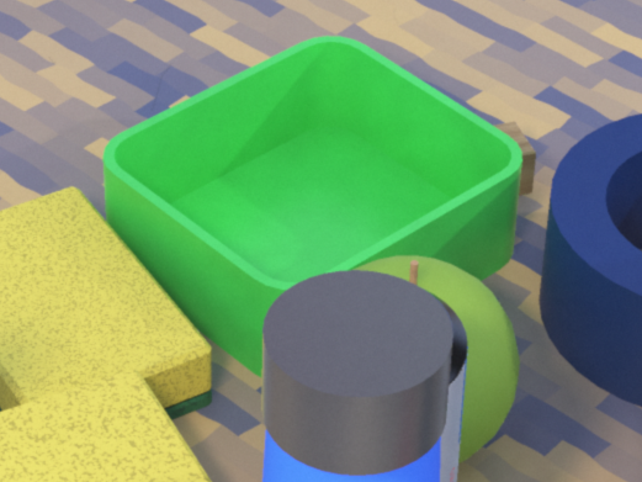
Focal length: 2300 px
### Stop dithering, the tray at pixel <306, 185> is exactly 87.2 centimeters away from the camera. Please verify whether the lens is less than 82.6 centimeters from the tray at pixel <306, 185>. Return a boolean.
False

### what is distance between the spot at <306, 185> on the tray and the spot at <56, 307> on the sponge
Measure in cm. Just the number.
13.3

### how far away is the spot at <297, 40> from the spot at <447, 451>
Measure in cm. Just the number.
36.2

